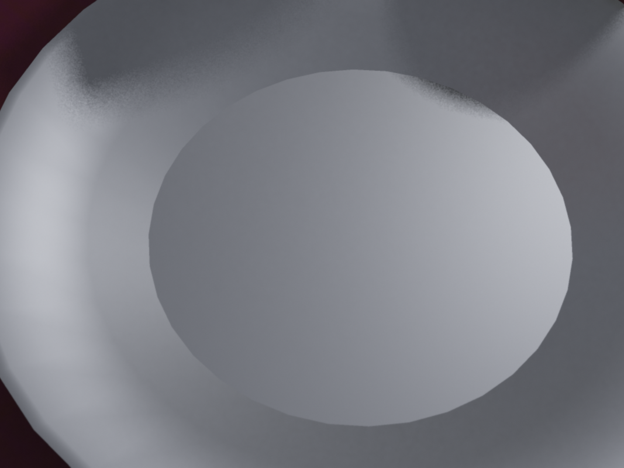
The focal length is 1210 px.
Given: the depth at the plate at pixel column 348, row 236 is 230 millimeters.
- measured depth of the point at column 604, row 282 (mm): 221
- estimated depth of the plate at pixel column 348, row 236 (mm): 230
